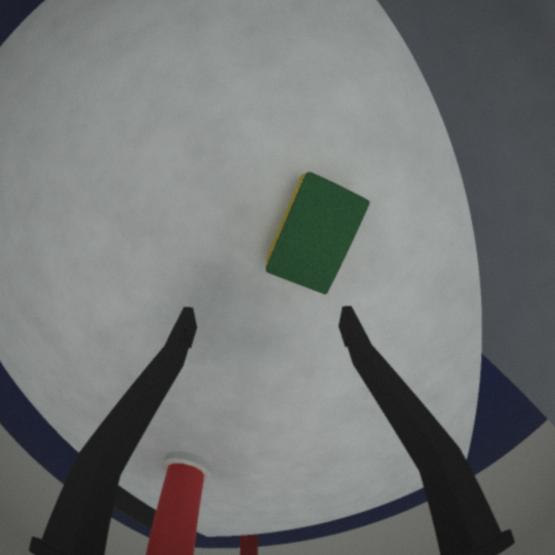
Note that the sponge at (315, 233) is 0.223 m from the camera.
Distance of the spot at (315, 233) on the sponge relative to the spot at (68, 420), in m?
Around 0.569 m.
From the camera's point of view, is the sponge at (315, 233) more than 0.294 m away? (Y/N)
N.
